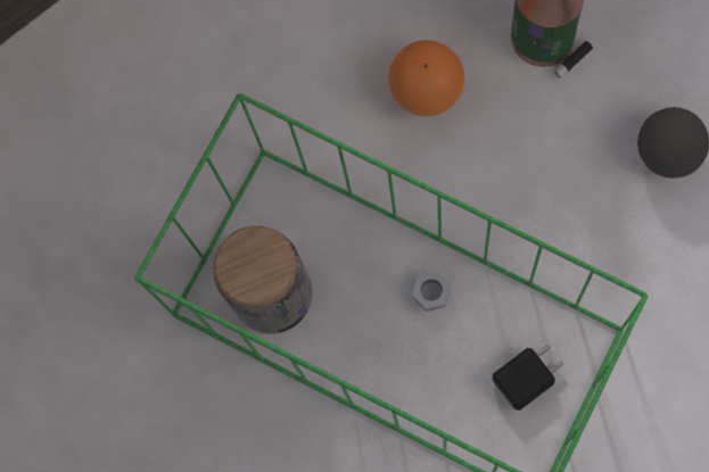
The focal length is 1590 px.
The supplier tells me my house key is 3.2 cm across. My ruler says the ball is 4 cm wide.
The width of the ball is 4 cm.
